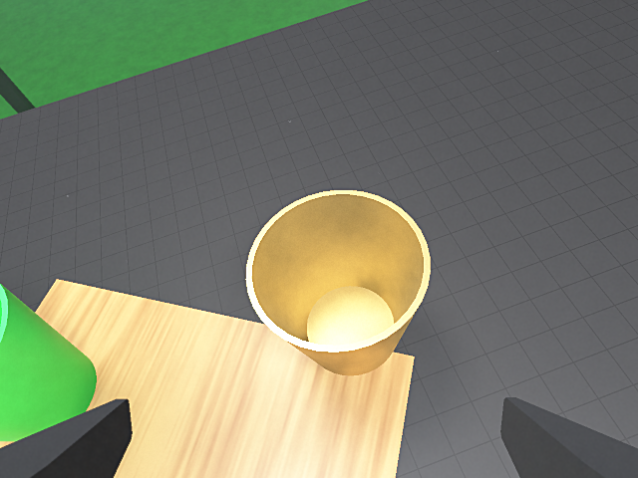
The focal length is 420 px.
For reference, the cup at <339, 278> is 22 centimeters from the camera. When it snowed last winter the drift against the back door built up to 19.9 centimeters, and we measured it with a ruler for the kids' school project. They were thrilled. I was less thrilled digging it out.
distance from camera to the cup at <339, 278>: 22 centimeters
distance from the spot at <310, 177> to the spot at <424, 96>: 10.6 centimeters
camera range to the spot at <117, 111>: 34.7 centimeters
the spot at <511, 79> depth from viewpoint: 30 centimeters
